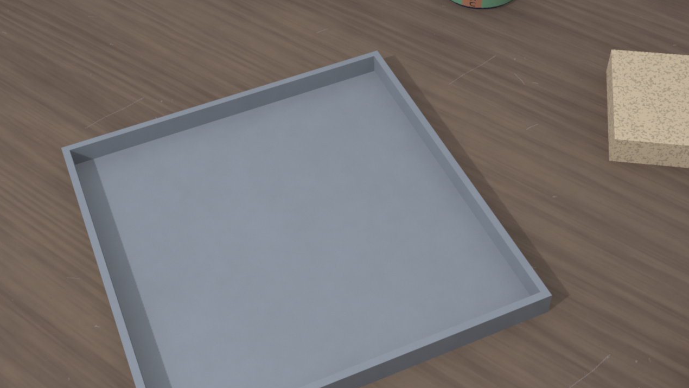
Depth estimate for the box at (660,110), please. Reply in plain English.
The box at (660,110) is at a depth of 762 millimetres.
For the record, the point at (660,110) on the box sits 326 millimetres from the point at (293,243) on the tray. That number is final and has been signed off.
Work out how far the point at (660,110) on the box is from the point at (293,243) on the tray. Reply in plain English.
The segment joining the point at (660,110) on the box and the point at (293,243) on the tray has a length of 326 millimetres.
